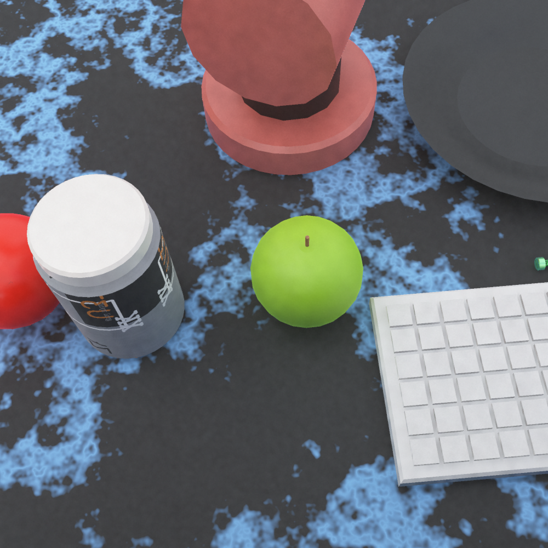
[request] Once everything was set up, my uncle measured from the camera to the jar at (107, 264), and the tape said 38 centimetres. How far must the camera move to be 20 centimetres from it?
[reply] 18 centimetres.
